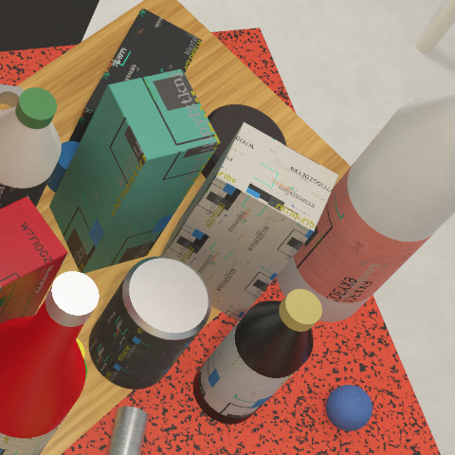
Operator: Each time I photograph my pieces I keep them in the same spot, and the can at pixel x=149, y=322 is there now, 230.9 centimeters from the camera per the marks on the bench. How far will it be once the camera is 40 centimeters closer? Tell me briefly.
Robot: It works out to 190.9 centimeters.
